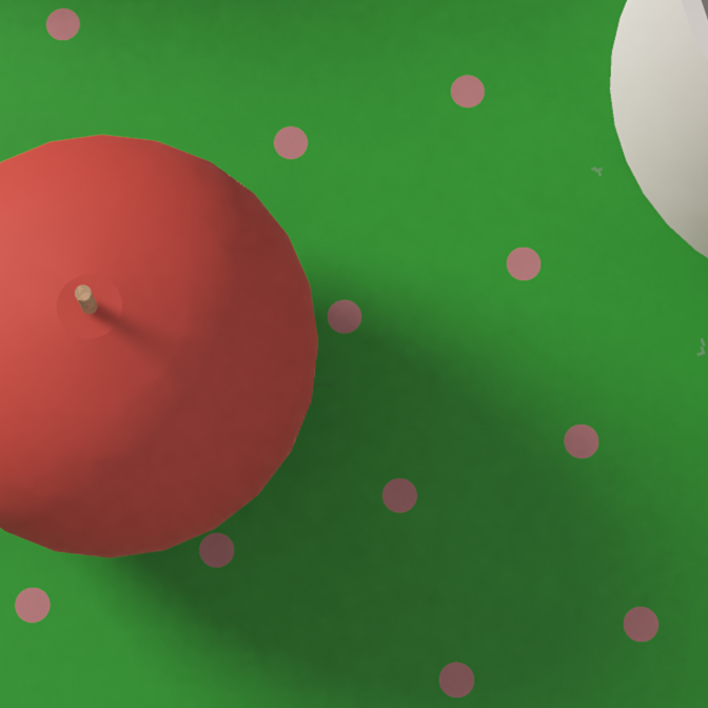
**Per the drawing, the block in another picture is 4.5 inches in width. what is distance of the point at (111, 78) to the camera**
17 inches

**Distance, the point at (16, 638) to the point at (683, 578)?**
4.8 inches

